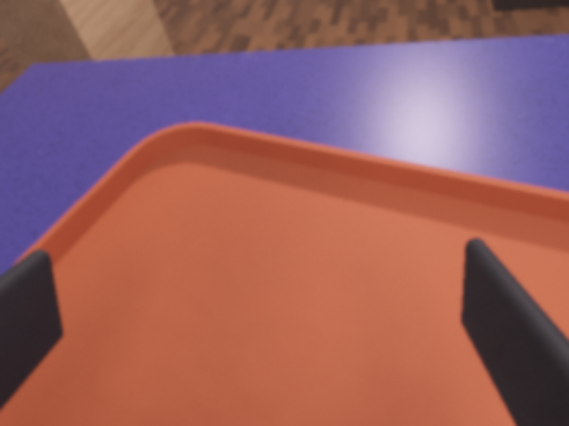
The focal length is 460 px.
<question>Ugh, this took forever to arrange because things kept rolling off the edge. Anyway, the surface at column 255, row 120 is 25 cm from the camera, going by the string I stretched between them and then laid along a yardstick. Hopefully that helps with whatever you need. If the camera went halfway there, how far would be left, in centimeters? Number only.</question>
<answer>12.5</answer>
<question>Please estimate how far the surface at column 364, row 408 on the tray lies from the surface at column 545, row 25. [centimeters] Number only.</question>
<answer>181.6</answer>
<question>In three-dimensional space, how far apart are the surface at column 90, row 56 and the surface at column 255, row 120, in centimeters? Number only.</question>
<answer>84.8</answer>
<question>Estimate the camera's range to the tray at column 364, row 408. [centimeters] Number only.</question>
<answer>14.4</answer>
